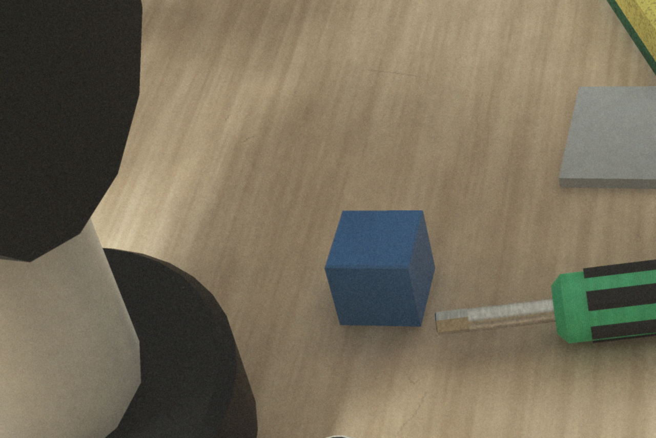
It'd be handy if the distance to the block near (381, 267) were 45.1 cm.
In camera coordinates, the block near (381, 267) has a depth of 48.3 cm.
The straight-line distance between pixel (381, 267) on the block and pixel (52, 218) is 13.8 cm.
